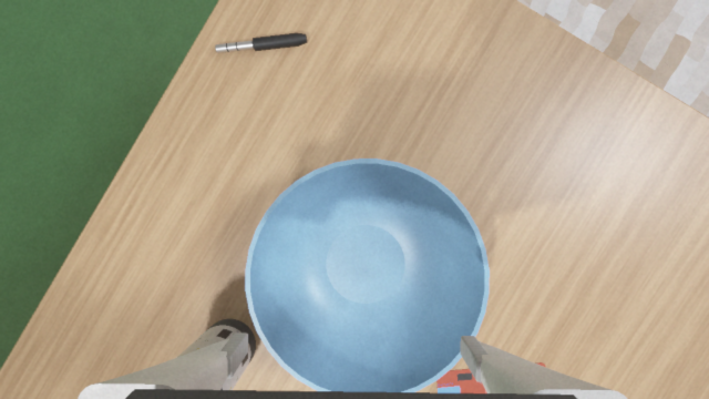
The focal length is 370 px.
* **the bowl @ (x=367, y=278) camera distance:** 29 centimetres
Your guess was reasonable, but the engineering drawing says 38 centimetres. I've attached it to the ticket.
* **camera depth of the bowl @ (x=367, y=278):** 38 centimetres
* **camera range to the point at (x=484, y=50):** 37.9 centimetres
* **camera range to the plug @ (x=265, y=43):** 37 centimetres
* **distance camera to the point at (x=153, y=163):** 38.6 centimetres
